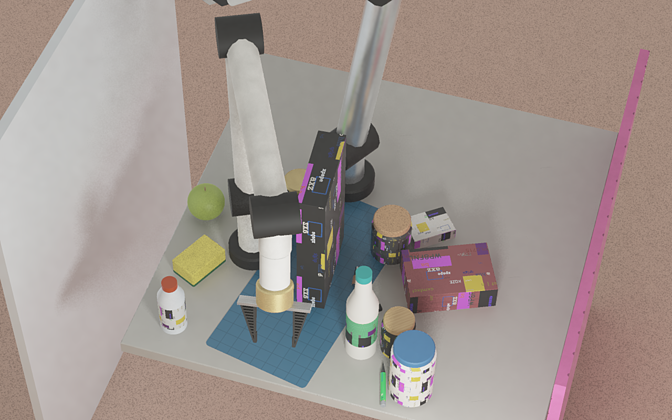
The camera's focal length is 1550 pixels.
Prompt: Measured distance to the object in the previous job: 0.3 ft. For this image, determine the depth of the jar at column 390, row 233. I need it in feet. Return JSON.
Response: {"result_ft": 9.8}

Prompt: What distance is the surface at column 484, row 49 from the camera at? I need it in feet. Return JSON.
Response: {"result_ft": 14.3}

